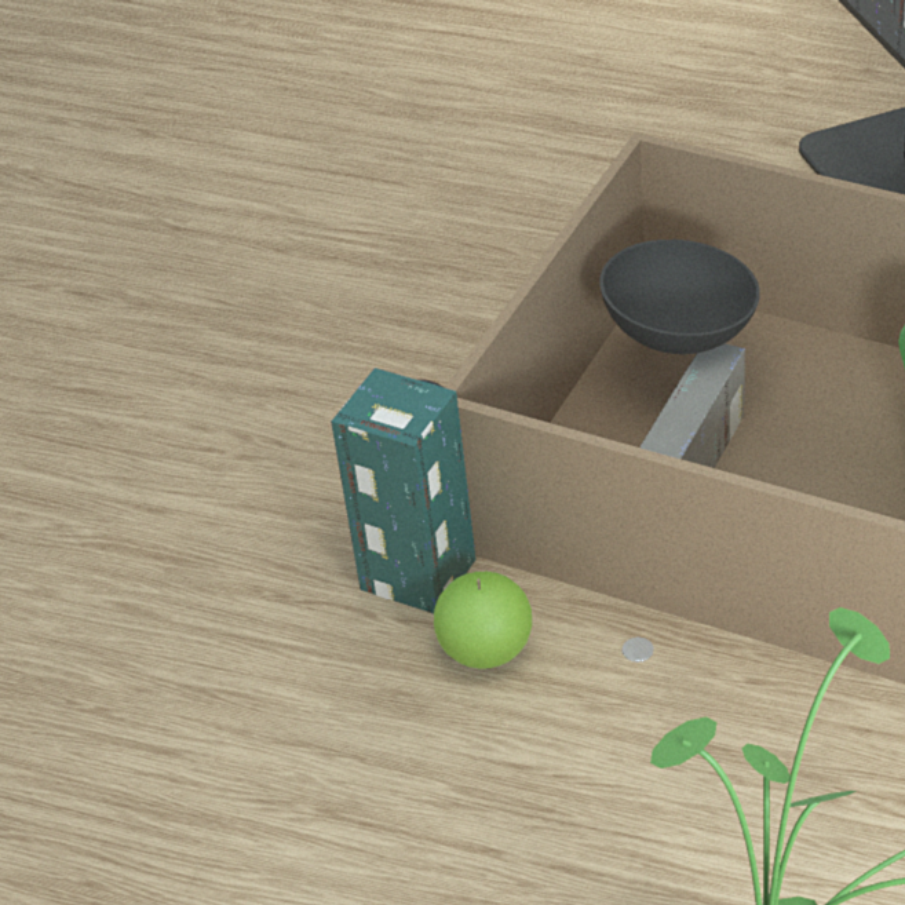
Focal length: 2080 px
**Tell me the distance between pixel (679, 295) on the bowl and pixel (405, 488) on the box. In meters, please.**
Roughly 0.37 m.

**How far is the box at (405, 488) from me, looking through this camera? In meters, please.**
Roughly 1.62 m.

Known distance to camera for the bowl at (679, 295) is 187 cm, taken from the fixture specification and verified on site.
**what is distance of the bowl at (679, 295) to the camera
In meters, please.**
1.87 m.

